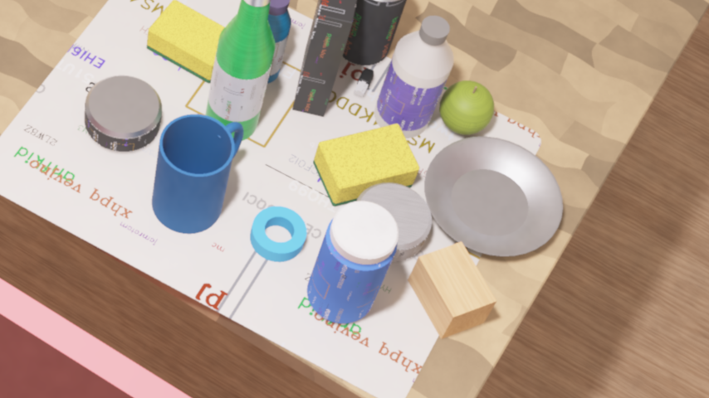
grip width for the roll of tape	0.06 m
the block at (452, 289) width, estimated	0.07 m
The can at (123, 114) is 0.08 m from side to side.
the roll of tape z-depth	1.46 m
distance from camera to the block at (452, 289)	1.4 m
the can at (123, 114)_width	0.08 m
